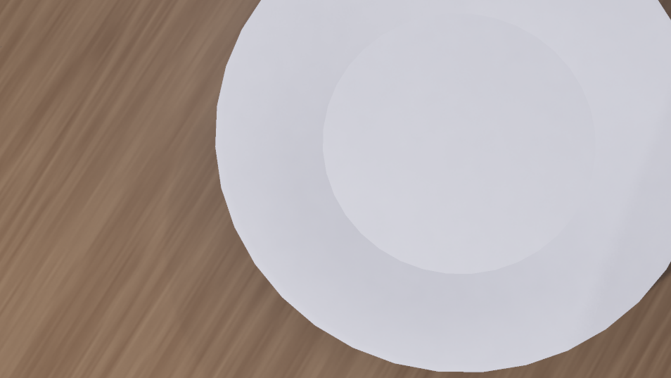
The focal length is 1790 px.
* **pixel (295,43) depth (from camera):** 691 mm
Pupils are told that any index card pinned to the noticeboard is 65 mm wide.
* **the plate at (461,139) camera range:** 687 mm
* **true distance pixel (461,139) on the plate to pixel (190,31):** 116 mm
